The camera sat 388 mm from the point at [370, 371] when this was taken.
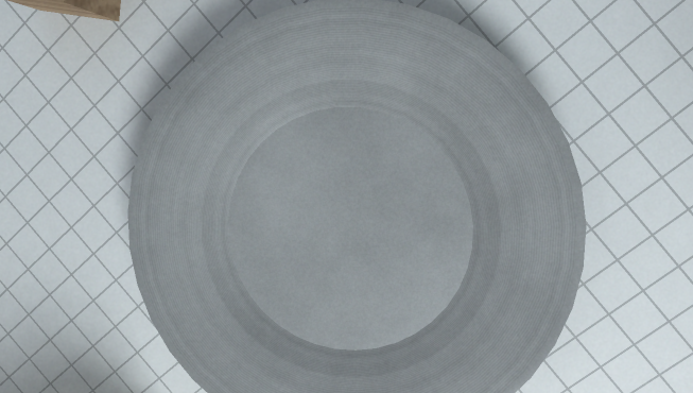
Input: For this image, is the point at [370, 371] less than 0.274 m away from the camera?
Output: no
